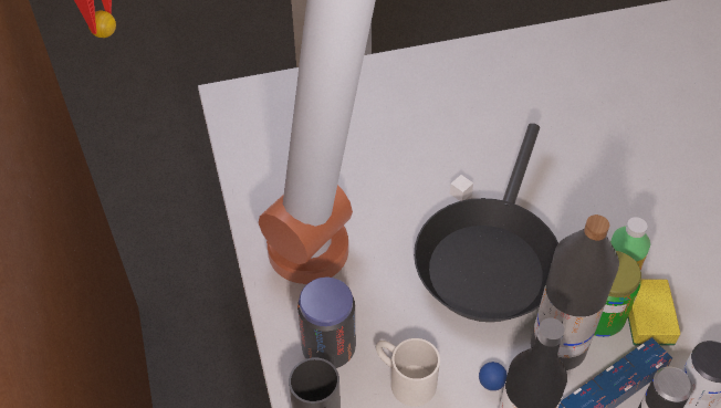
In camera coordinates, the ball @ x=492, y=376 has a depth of 134.5 centimeters.
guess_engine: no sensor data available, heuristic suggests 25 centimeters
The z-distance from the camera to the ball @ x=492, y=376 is 134.5 centimeters.
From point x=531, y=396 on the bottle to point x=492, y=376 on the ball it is 18.8 centimeters.
